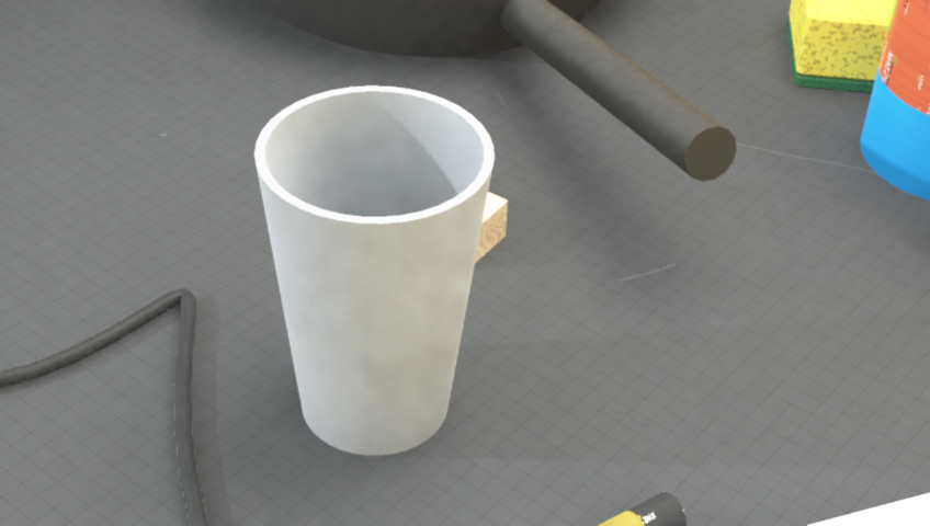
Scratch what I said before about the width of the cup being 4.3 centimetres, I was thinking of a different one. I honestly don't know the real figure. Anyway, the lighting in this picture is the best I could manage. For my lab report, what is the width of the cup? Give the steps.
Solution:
Depth ~ 48.1 cm
Opposite edges: (280, 287), (476, 250)
Apparent span = sqrt((476 - 280)**2 + (287 - 250)**2) = 199 px
Focal length ~ 1510 px
Physical span = depth * apparent span / focal length = 48.1 * 199 / 1510 = 6.3 cm
